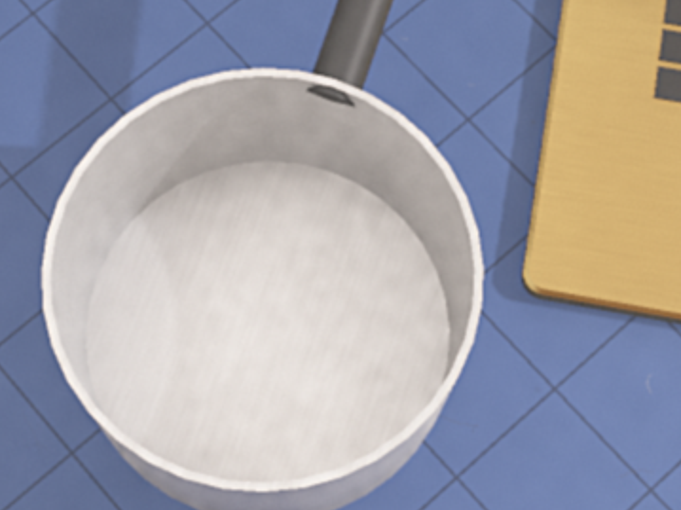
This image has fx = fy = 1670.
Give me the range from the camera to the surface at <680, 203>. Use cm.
74.4 cm
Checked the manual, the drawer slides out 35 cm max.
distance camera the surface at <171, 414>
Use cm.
71.9 cm
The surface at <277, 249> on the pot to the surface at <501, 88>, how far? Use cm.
13 cm
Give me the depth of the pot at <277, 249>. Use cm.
74.3 cm
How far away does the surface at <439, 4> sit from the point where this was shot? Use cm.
78.5 cm
